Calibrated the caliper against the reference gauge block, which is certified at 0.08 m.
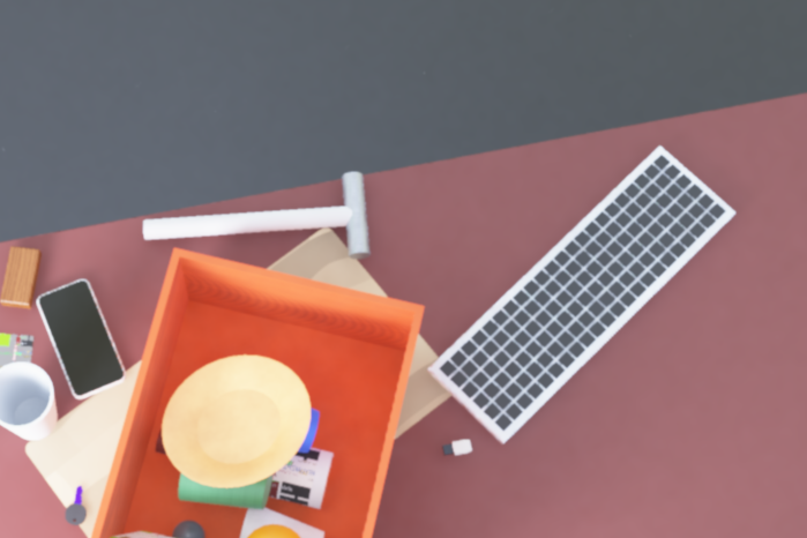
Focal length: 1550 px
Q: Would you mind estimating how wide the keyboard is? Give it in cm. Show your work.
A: Depth: about 195.4 cm
Endpoints: (546, 256), (618, 329)
Apparent span = sqrt((618 - 546)^2 + (329 - 256)^2) = 103 px
Physical span = depth * apparent span / focal length = 195.4 * 103 / 1550 = 13.0 cm
